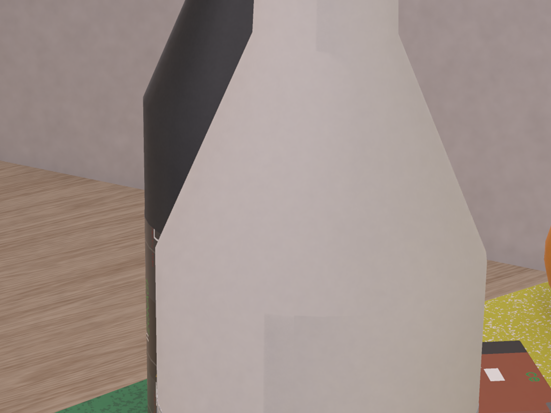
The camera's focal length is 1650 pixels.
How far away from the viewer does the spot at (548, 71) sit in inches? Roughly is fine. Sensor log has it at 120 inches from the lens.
120 inches
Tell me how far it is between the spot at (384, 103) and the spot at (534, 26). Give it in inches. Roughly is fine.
108 inches
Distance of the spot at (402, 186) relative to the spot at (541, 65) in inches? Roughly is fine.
108 inches
